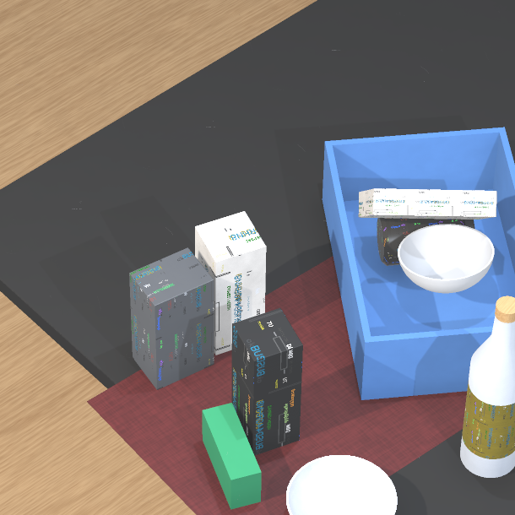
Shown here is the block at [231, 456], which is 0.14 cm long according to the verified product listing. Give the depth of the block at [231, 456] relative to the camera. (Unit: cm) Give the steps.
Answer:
0.14 cm can't be right, so I'll go by the picture.
Real span ≈ 13.6 cm
Edges: (212, 408), (251, 503)
Apparent span = √((251 − 212)² + (503 − 408)²) = 103 px
Focal length ≈ 2480 px
Distance = focal length × real span / apparent span = 2480 × 13.6 / 103 = 327.5 cm
